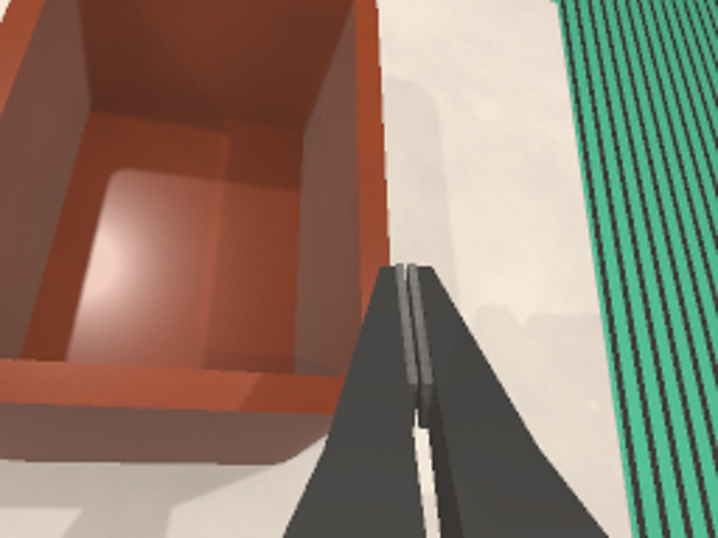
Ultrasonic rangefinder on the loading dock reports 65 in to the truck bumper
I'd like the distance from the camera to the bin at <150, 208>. 9 in
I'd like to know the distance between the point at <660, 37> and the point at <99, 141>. 88 in
